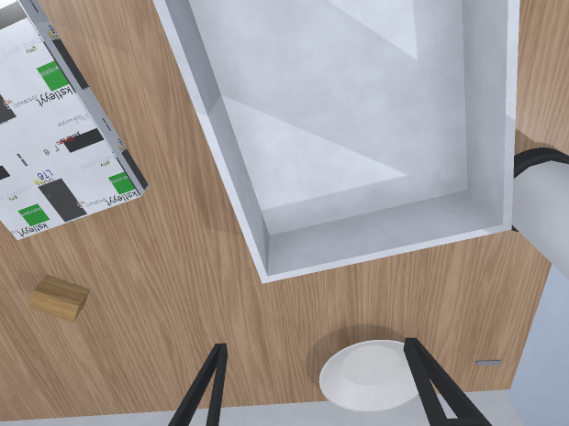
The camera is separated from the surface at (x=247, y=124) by 352 mm.
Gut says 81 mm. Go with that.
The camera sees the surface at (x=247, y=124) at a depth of 352 mm.
